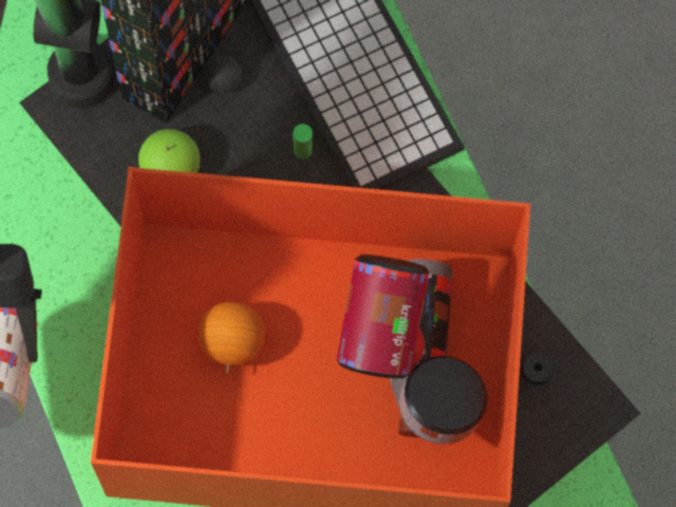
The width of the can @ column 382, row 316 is 0.07 m.
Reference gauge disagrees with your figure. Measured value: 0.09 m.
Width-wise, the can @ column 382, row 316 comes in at 0.09 m.
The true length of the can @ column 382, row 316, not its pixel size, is 0.14 m.
